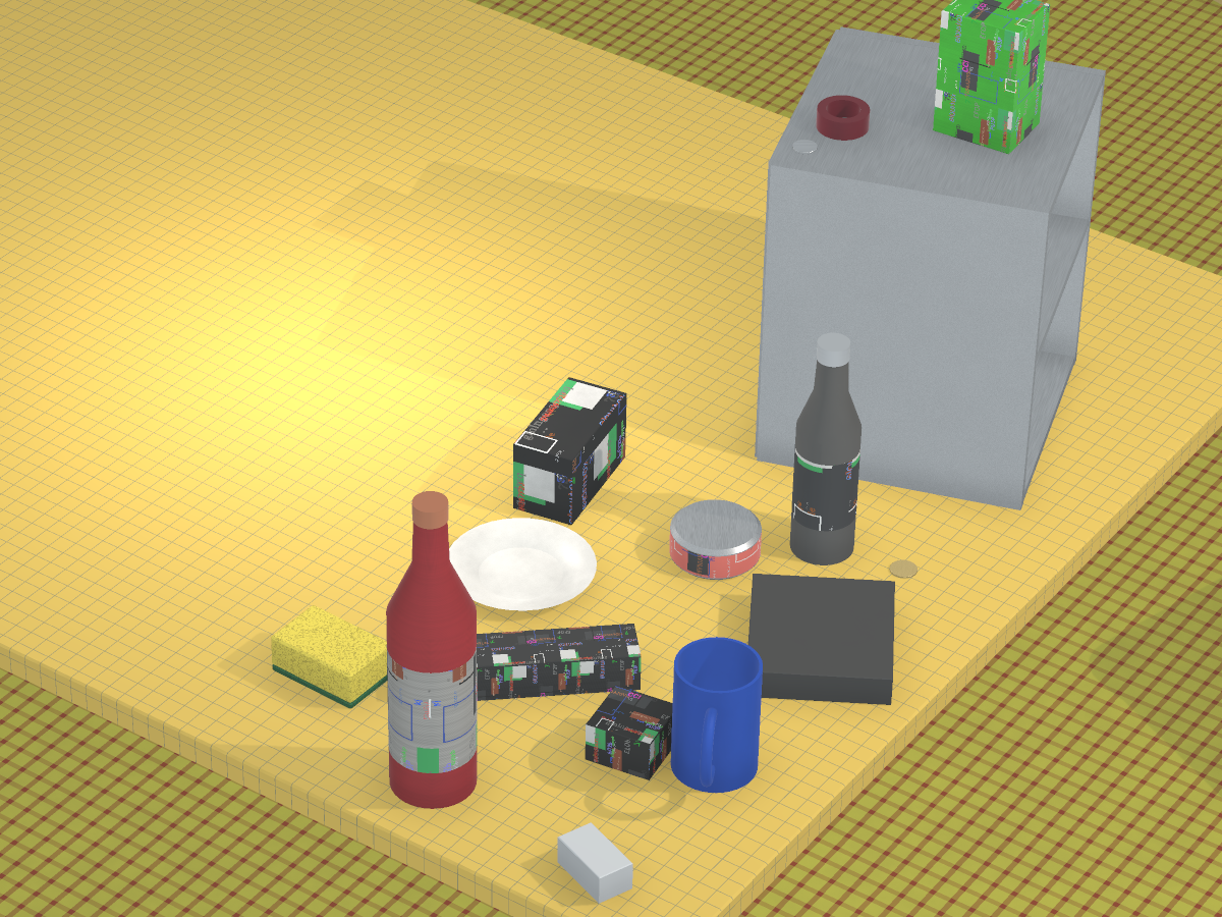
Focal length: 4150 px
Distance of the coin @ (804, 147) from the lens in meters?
Estimated at 3.81 m.
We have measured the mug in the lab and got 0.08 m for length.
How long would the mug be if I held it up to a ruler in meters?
From what you told me, 0.08 m.
